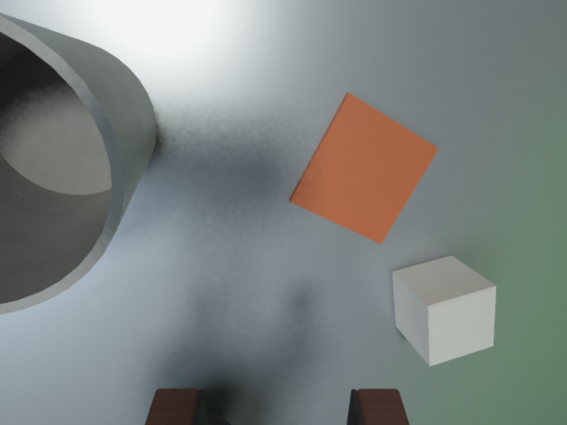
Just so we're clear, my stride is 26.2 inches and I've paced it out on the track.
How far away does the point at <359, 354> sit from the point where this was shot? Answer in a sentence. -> It's about 10.8 inches away.
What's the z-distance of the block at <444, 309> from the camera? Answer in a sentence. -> It's roughly 8.7 inches from the lens.
